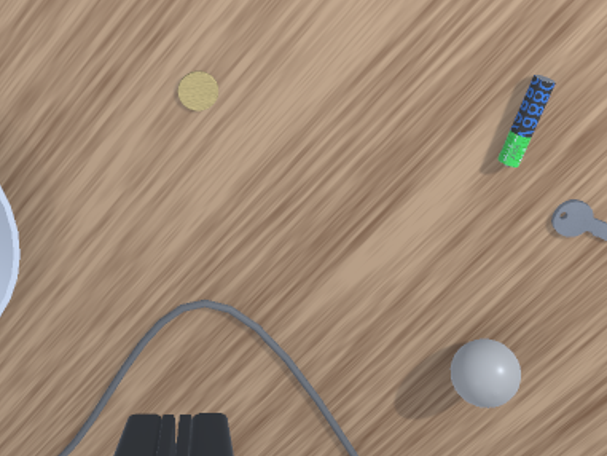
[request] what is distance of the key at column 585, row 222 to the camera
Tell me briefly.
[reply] Depth: 46.1 centimetres.
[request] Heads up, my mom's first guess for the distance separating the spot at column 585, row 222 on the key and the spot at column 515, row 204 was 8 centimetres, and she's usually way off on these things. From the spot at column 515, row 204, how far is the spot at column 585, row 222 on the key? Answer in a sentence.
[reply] They're about 3.7 centimetres apart.
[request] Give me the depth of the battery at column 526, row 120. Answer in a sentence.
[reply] I'd estimate 42.4 centimetres.
